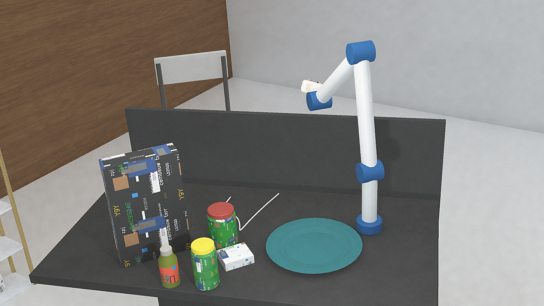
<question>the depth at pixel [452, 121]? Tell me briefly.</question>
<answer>The distance between the lens and pixel [452, 121] is 468 cm.</answer>
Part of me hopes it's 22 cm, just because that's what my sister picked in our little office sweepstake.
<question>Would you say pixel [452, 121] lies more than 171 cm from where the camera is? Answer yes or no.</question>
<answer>Yes</answer>
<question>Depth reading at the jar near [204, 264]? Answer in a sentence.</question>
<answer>Seen from the camera, the jar near [204, 264] lies at a depth of 156 cm.</answer>
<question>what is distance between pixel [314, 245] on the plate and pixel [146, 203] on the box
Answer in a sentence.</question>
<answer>The straight-line distance between pixel [314, 245] on the plate and pixel [146, 203] on the box is 47 cm.</answer>
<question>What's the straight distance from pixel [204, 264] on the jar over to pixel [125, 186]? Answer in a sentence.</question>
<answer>Going straight from pixel [204, 264] on the jar to pixel [125, 186] covers 28 cm.</answer>
